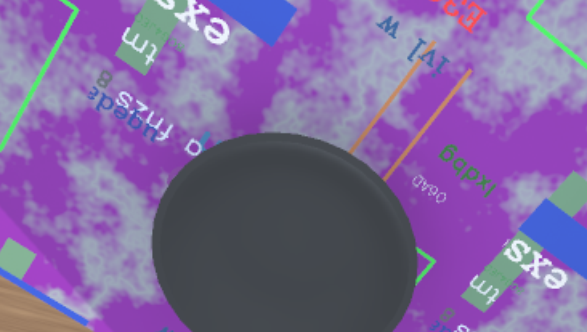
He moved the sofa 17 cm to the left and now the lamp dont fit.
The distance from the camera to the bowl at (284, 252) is 26 cm.
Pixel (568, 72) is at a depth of 22.3 cm.
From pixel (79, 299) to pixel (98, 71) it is 9.2 cm.
